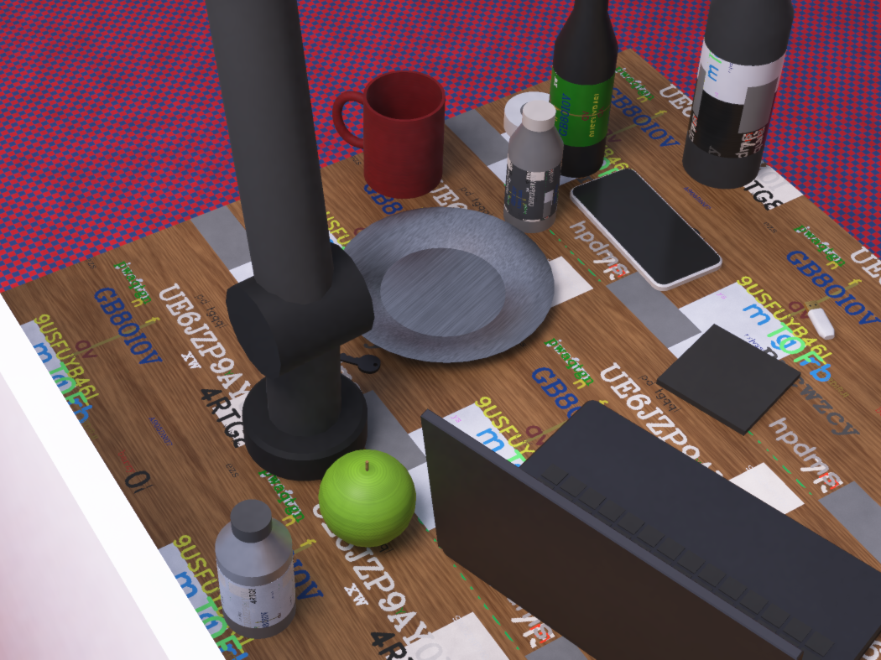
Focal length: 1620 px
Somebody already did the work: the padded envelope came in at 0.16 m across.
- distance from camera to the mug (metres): 1.5
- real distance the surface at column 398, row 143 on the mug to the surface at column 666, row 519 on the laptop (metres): 0.5
